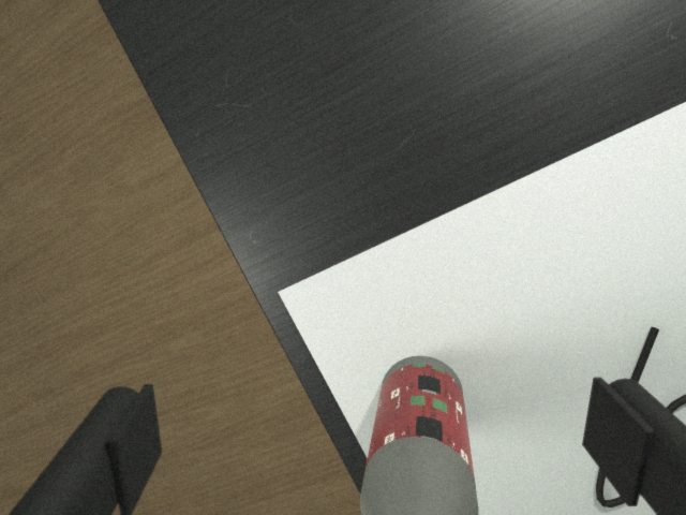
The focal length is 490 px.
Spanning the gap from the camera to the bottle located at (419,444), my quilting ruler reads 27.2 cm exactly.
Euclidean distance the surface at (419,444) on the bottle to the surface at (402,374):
8.9 cm.
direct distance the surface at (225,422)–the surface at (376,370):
122.1 cm.
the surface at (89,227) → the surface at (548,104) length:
138.1 cm.
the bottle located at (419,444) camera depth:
27.2 cm.
